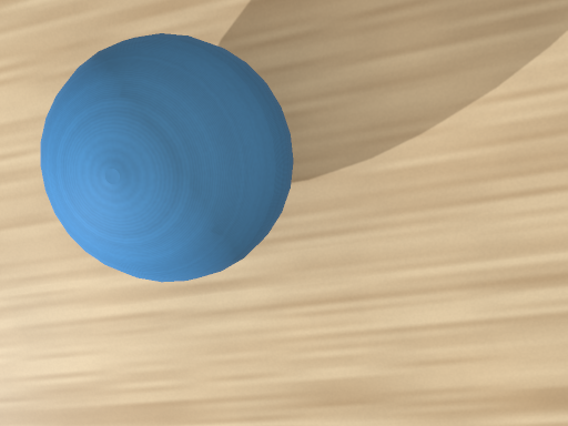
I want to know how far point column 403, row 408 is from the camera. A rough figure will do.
6 inches.

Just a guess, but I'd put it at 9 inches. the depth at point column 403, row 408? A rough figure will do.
6 inches.

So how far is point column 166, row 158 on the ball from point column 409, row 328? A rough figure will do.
4 inches.

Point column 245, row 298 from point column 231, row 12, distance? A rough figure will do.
3 inches.

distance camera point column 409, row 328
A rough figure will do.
6 inches.

